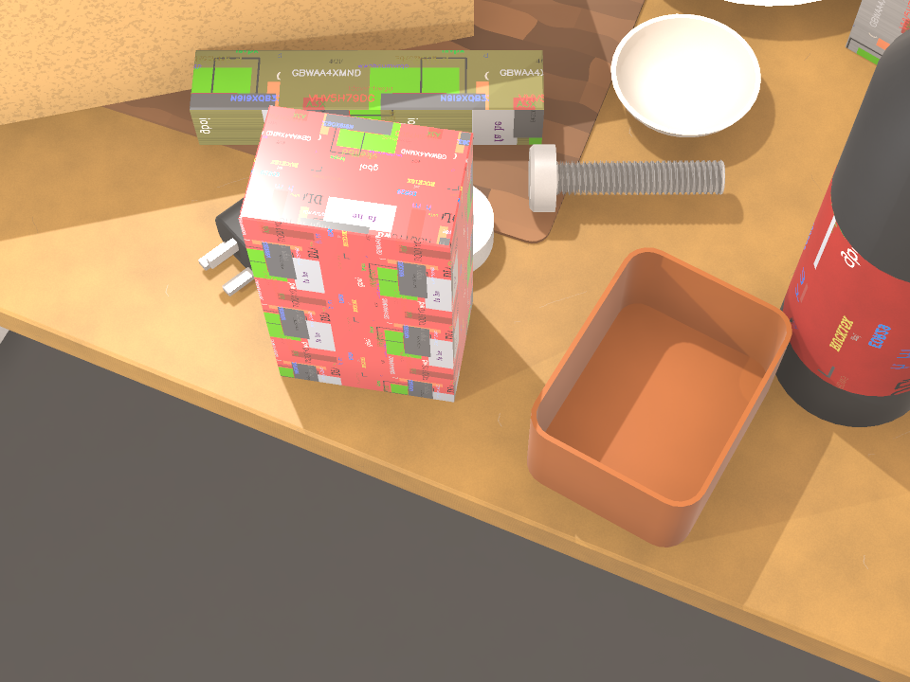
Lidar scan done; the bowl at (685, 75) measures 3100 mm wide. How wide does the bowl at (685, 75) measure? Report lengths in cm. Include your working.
3100 mm can't be right, so I'll go by the picture.
Depth ≈ 86.7 cm
Edges: (611, 75), (759, 75)
Apparent span = 759 - 611 = 148 px
Focal length ≈ 1480 px
Physical span = depth * apparent span / focal length = 86.7 * 148 / 1480 = 8.7 cm
